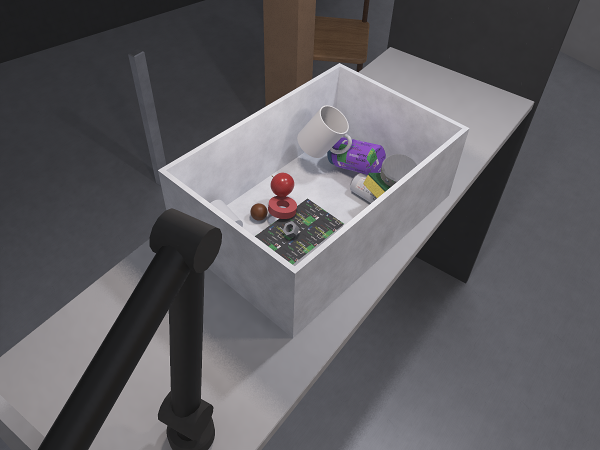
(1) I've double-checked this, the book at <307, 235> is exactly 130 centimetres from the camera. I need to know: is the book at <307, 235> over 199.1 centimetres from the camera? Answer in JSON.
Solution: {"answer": false}
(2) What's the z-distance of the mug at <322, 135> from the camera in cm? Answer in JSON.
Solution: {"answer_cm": 134.8}
